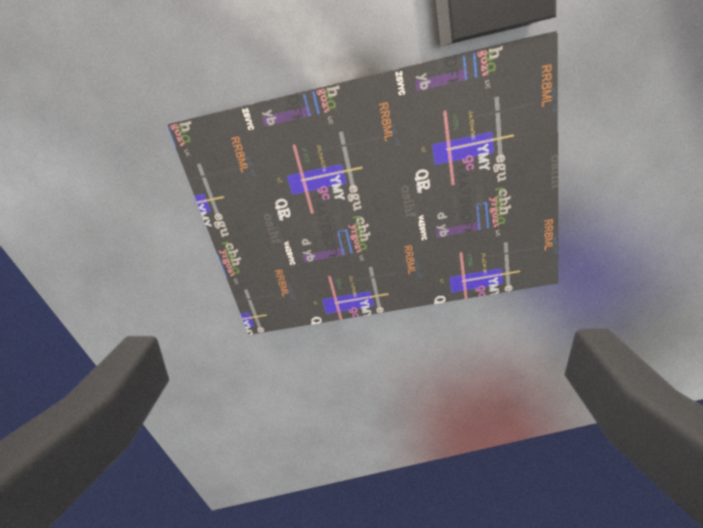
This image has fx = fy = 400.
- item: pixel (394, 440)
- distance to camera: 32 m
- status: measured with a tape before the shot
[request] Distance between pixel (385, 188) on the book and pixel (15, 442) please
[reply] 16.8 centimeters
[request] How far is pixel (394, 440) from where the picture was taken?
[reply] Roughly 31.6 centimeters. The 32 m figure must have the wrong number or unit.
